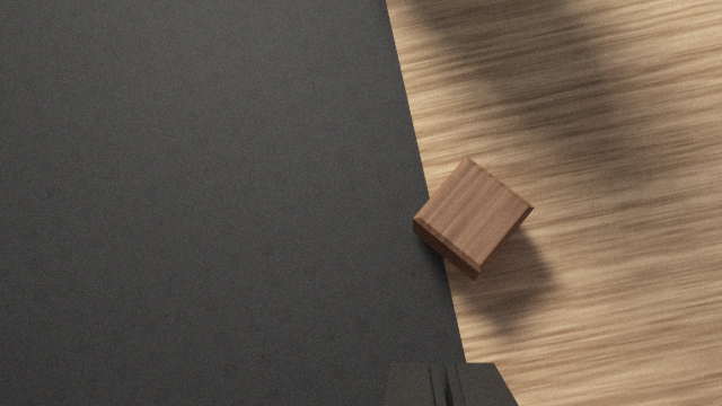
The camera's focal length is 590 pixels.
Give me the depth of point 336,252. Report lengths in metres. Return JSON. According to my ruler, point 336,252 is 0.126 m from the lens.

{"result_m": 0.126}

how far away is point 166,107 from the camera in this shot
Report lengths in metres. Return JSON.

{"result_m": 0.138}

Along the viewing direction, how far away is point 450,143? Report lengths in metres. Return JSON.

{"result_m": 0.129}

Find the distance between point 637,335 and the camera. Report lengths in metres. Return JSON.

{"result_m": 0.116}

